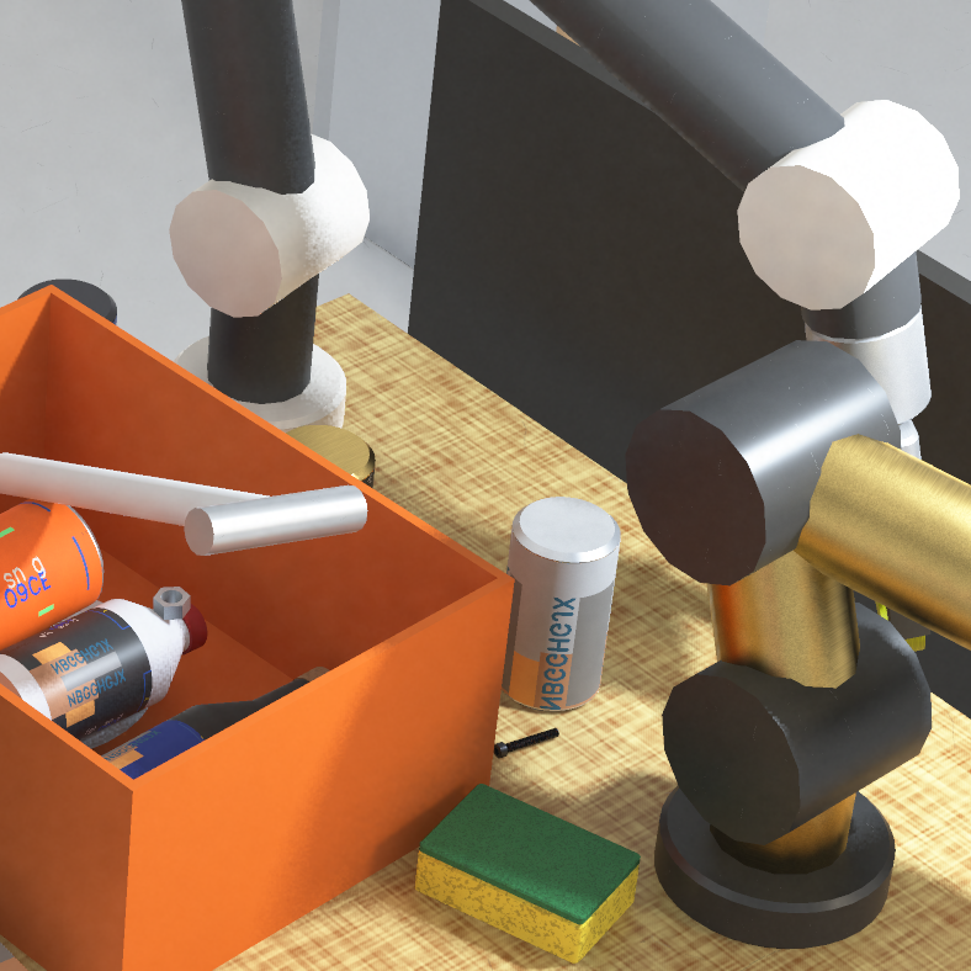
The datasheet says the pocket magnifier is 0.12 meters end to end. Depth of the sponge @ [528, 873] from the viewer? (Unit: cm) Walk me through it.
Real size ≈ 11.9 cm
Opposite edges: (433, 828), (620, 915)
Size in the image = √((620 − 433)² + (915 − 828)²) = 206 px
Focal length ≈ 4290 px
Depth = focal length × real size / size in the image = 4290 × 11.9 / 206 = 247.8 cm
